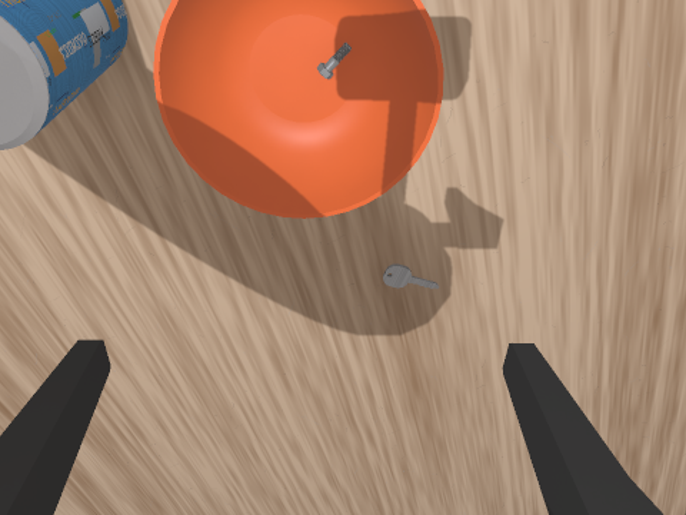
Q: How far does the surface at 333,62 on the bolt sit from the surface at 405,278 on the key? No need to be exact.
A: 18 cm.
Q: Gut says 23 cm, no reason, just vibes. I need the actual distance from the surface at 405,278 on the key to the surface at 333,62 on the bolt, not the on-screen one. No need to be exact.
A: 18 cm.
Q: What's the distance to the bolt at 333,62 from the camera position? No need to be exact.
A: 33 cm.
